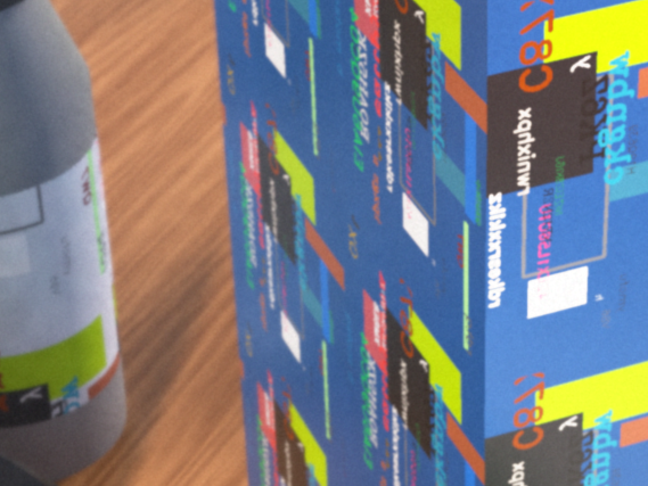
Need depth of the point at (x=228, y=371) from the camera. 44.7 centimeters
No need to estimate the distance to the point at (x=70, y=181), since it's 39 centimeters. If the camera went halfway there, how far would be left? 19.5 centimeters
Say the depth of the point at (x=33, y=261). 39.2 centimeters
